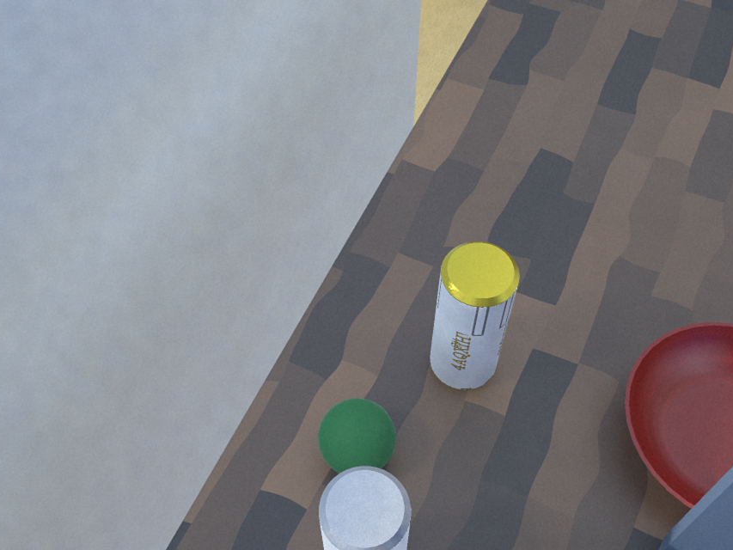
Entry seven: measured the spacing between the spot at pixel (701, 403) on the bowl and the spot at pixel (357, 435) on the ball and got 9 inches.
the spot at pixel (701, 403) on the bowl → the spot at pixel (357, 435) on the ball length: 9 inches.
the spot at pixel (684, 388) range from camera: 22 inches.
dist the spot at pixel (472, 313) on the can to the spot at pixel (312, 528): 6 inches.
